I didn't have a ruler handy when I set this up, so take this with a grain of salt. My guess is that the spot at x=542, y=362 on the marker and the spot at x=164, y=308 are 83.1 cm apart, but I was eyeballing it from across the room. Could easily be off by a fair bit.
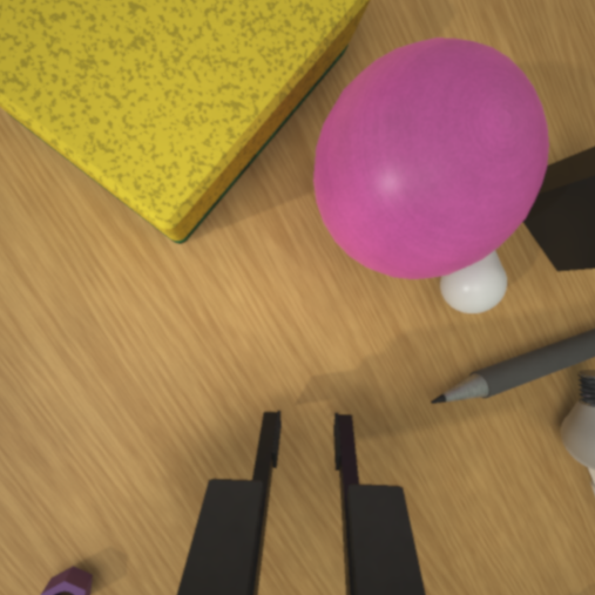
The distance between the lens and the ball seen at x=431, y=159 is 7.5 cm.
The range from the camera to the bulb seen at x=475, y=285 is 12.3 cm.
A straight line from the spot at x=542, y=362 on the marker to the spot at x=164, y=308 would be 16 cm long.
